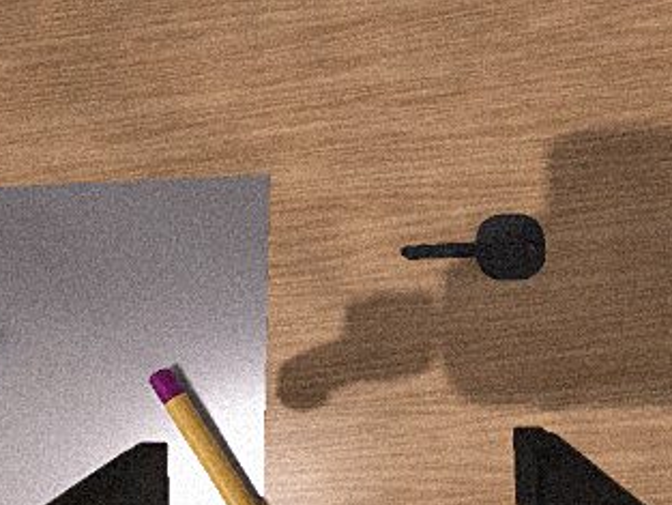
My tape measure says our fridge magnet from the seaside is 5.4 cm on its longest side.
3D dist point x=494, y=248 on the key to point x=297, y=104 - 11 cm.
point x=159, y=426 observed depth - 20.3 cm.
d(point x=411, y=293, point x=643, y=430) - 10.4 cm.
